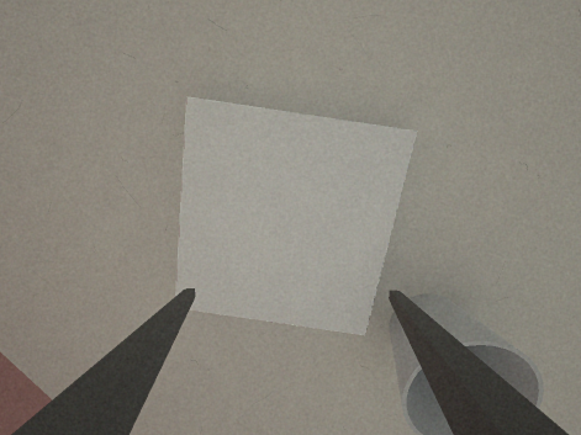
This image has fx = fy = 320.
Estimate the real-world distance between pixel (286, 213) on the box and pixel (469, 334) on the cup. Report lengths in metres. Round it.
0.14
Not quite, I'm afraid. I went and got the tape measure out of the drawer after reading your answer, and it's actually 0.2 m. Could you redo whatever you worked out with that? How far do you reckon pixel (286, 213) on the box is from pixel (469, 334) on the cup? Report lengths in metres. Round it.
0.2
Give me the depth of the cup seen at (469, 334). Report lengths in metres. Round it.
0.3
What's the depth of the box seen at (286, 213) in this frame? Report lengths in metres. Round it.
0.33
